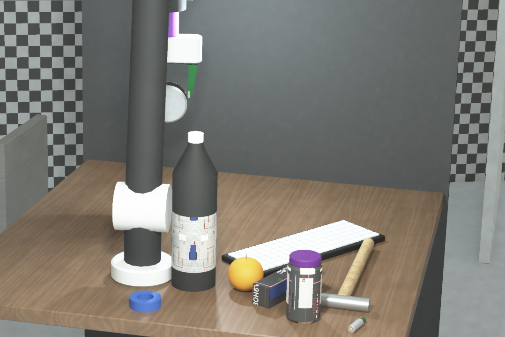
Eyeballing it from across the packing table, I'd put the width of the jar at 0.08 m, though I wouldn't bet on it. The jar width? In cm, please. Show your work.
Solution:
Depth: about 247.6 cm
Edge pixels: (286, 286), (321, 287)
Span in pixels = sqrt((321 - 286)^2 + (287 - 286)^2) = 35 px
Focal length: about 1330 px
True span = depth * span in pixels / focal length = 247.6 * 35 / 1330 = 6.5 cm
